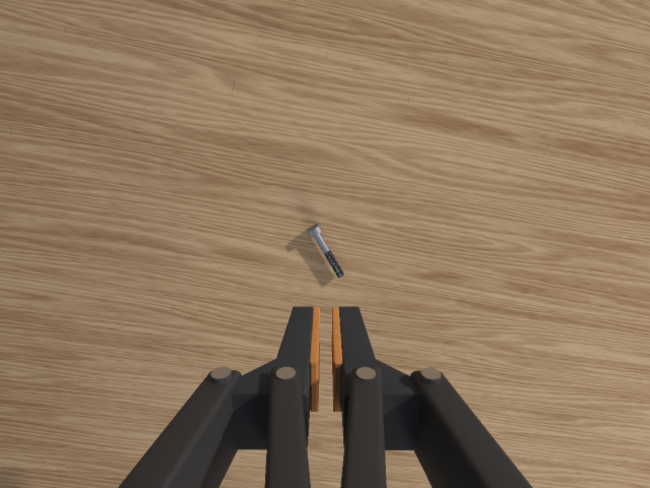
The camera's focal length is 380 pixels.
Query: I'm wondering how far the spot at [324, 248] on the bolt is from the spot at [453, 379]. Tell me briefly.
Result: Roughly 140 millimeters.
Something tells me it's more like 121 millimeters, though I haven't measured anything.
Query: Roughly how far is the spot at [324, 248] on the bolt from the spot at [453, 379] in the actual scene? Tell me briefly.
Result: Just about 140 millimeters.
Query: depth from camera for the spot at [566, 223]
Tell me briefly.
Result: Around 245 millimeters.
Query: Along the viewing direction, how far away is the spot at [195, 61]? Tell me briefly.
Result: 208 millimeters from the camera.
